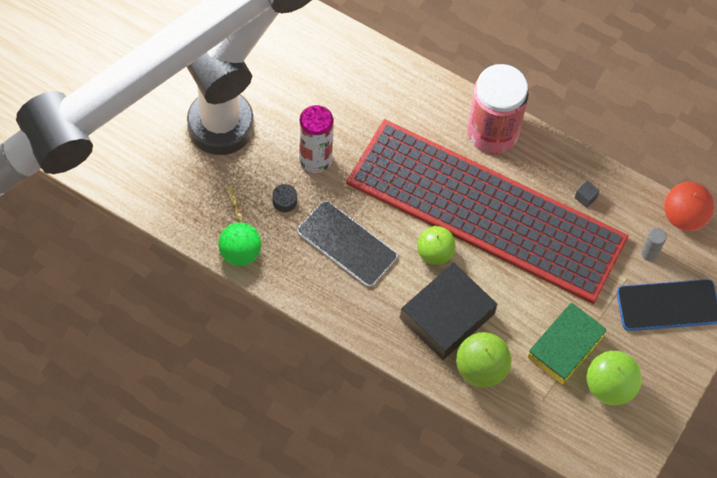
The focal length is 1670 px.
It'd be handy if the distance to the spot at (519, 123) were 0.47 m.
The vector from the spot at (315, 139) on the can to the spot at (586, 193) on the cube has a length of 0.44 m.
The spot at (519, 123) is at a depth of 2.62 m.
